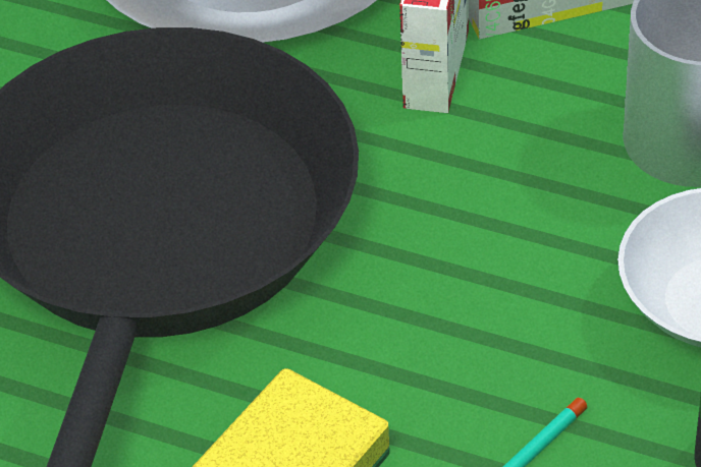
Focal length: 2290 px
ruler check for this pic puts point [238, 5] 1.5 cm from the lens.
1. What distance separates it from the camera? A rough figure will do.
It looks closer to 1.5 m, so I'd double-check that 1.5 cm.
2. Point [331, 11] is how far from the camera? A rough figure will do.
Around 1.5 m.
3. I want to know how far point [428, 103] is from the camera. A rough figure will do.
Close to 1.4 m.
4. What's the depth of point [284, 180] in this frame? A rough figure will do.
It's about 1.4 m away.
